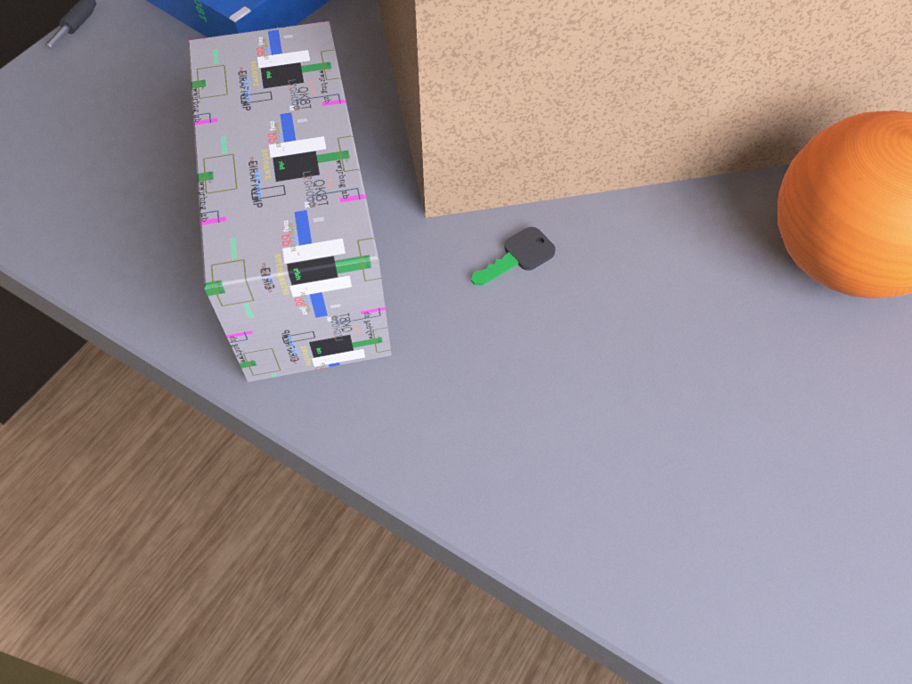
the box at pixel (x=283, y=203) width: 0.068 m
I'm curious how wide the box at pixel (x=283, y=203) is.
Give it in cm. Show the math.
Physical span = 6.8 cm (from the question)
Answer: 6.8 cm
